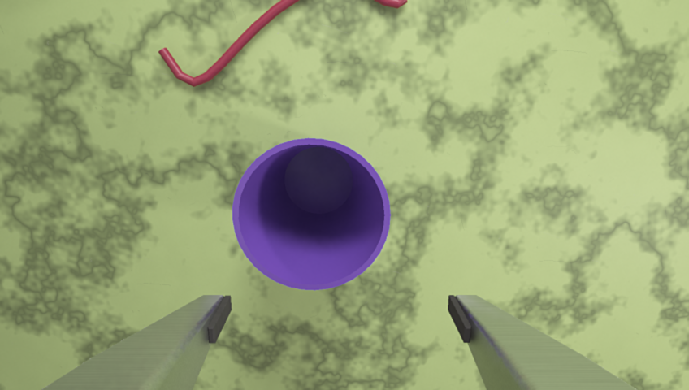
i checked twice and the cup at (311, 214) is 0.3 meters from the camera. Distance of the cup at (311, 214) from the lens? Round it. 0.3 meters
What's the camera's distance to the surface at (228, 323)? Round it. about 0.32 meters
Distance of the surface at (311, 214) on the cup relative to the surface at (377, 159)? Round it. about 0.06 meters
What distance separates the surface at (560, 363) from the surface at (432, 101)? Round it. about 0.23 meters
